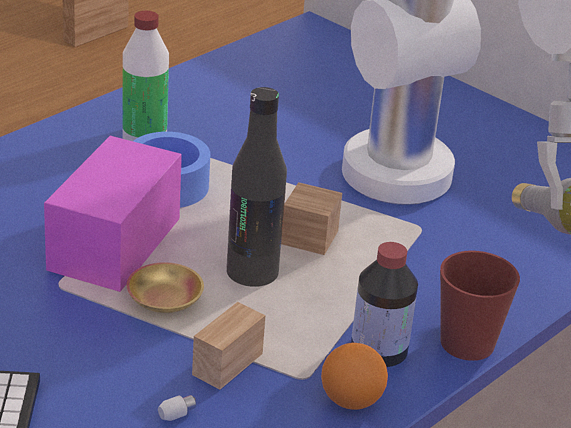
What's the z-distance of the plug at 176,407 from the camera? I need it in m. 1.37 m from the camera.
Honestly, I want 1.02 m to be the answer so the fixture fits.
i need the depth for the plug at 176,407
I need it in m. 1.37 m, roughly.
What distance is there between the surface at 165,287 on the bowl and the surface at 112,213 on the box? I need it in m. 0.11 m
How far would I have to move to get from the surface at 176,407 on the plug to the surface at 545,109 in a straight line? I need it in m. About 0.81 m apart.
